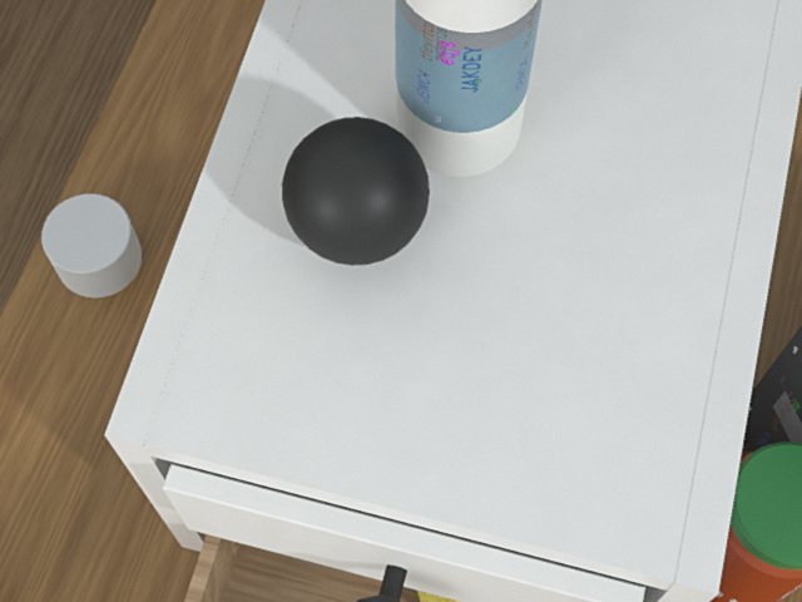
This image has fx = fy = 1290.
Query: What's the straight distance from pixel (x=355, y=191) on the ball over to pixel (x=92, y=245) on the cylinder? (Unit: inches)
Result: 12 inches
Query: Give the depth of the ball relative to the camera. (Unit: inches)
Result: 21 inches
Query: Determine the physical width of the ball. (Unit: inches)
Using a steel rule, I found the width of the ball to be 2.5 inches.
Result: 2.5 inches
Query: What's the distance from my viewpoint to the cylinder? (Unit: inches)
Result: 31.4 inches
